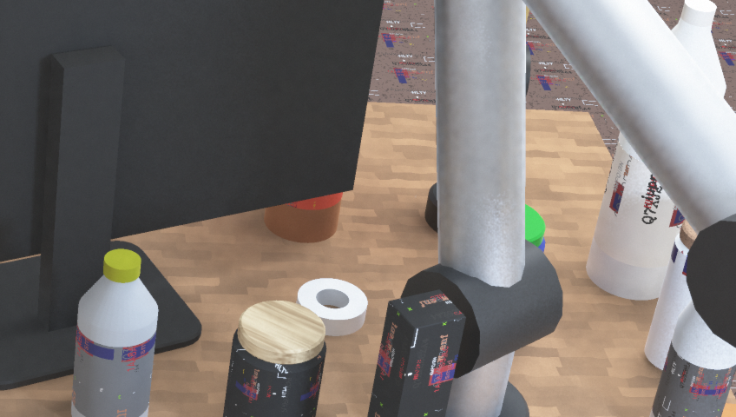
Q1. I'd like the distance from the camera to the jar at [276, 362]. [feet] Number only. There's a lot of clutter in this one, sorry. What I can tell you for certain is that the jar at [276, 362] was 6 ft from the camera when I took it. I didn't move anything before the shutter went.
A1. 6

